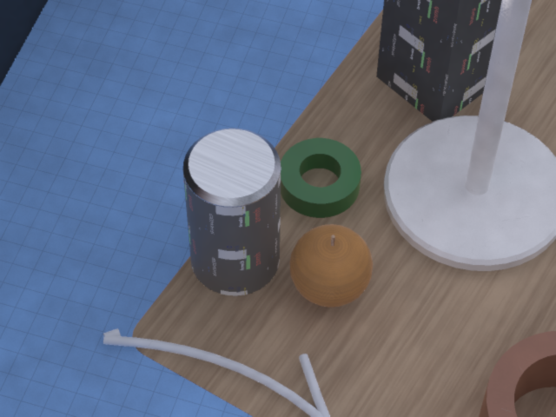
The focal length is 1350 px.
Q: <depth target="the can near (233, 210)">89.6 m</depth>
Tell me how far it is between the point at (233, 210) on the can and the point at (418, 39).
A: 23.3 cm
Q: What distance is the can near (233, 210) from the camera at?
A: It looks closer to 89.6 cm, so I'd double-check that 89.6 m.
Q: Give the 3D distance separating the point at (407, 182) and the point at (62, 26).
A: 33.1 cm
